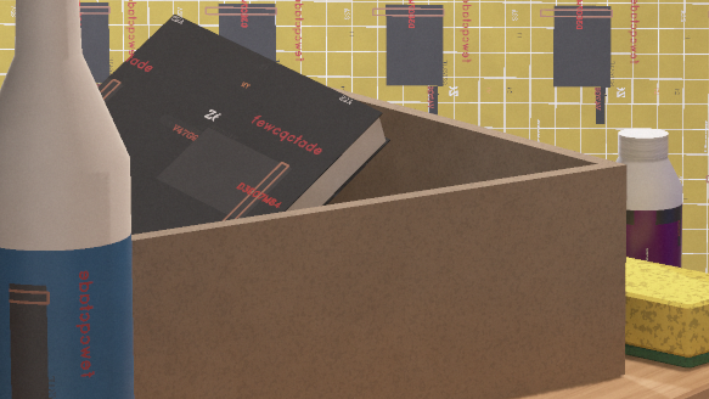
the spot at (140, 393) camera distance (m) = 2.05
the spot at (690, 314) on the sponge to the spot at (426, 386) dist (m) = 0.18
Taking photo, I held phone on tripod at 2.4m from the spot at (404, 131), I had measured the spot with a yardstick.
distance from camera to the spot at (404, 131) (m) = 2.4
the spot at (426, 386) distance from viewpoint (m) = 2.19
